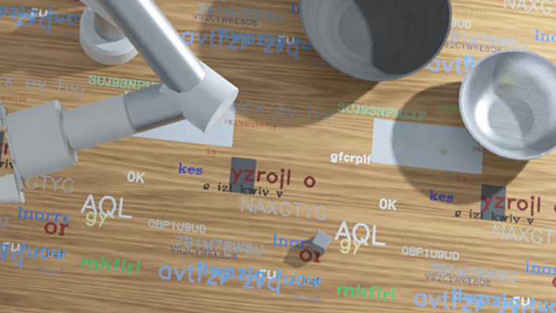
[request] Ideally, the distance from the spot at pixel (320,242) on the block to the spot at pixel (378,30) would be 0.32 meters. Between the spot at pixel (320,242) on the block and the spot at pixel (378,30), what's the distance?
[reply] 0.27 meters
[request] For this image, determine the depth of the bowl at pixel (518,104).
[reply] 3.1 meters
